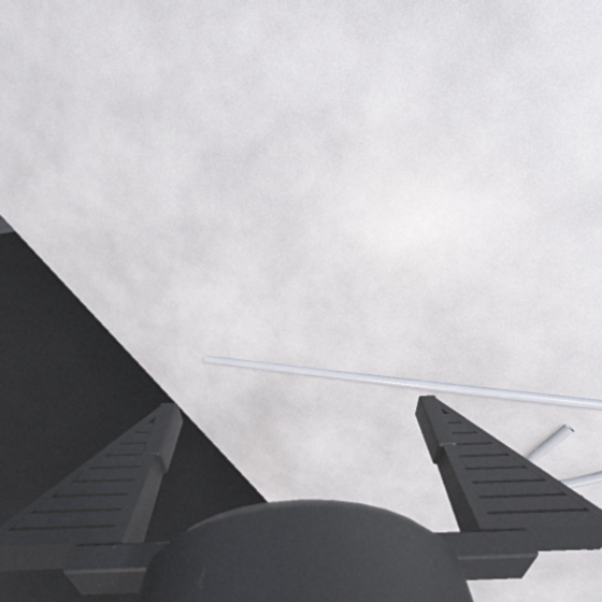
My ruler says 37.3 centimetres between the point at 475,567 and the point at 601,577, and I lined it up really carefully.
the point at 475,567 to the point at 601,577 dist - 37.3 centimetres.
